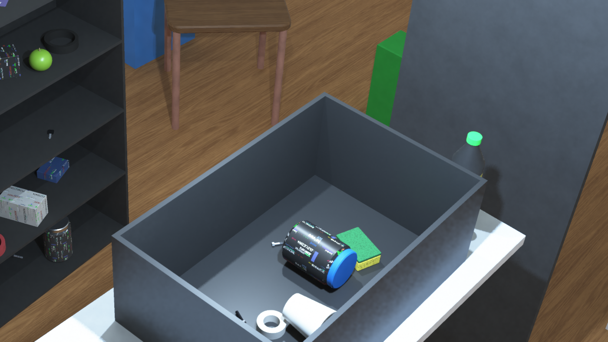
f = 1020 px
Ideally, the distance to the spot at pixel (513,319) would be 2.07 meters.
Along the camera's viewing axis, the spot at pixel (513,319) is 2.65 meters out.
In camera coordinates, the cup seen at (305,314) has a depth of 1.86 meters.
